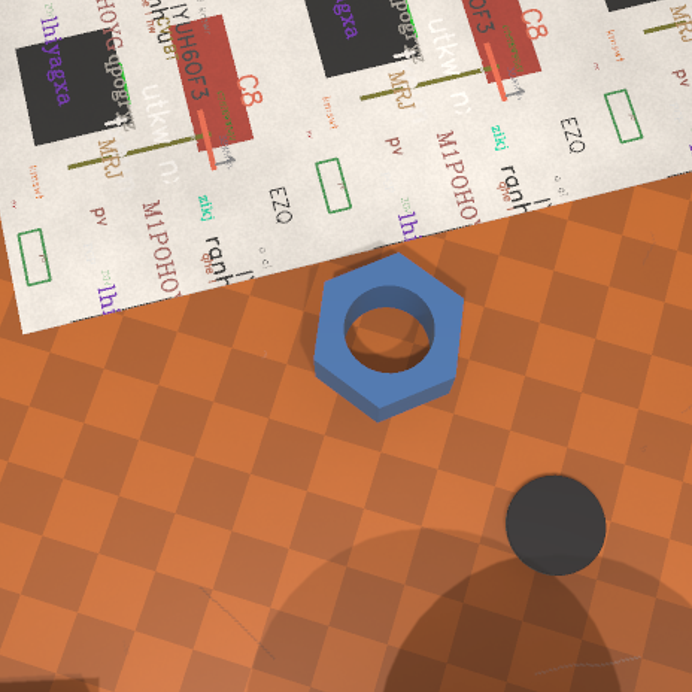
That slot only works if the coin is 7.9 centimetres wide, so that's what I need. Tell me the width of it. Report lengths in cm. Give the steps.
Distance from the camera ≈ 25.4 cm
Edge pixels: (519, 489), (591, 561)
Apparent size = √((591 − 519)² + (561 − 489)²) = 102 px
Focal length ≈ 1110 px
True size = distance from the camera × apparent size ÷ focal length = 25.4 × 102 ÷ 1110 = 2.3 cm
